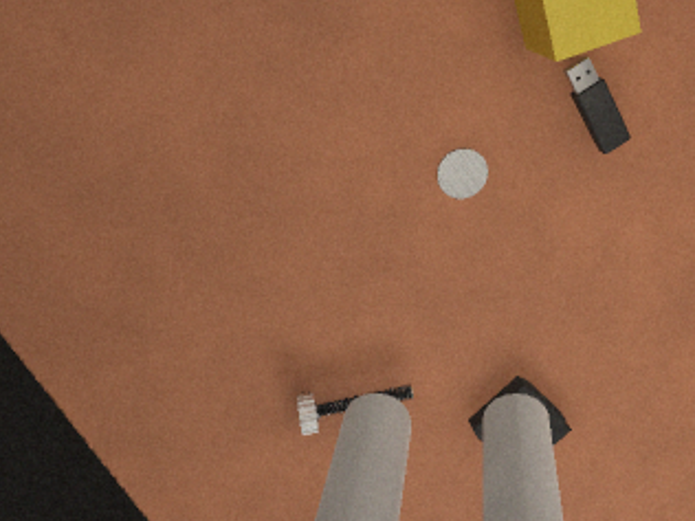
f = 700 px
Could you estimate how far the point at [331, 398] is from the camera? Roughly 35.4 centimetres.
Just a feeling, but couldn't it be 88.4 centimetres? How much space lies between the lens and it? Roughly 35.4 centimetres.
